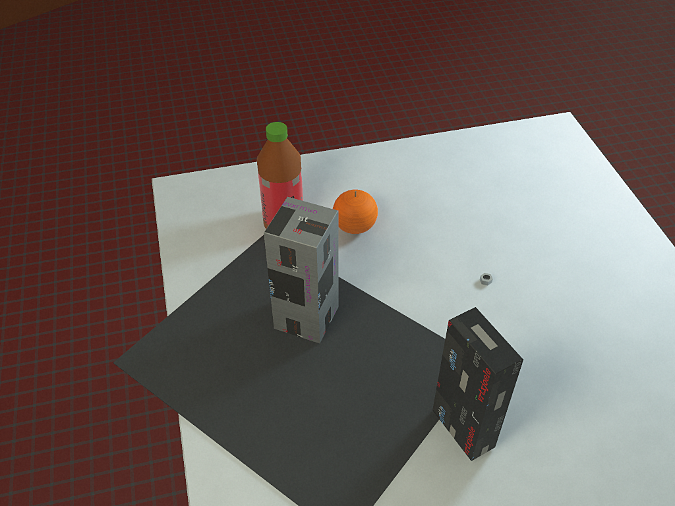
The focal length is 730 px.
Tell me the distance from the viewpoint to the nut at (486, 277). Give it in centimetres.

107.7

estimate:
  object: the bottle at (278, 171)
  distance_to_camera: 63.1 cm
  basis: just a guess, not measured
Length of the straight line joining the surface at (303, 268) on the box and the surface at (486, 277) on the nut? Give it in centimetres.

31.9

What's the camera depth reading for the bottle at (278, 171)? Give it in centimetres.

104.6

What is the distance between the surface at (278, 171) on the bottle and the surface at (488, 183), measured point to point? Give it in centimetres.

38.1

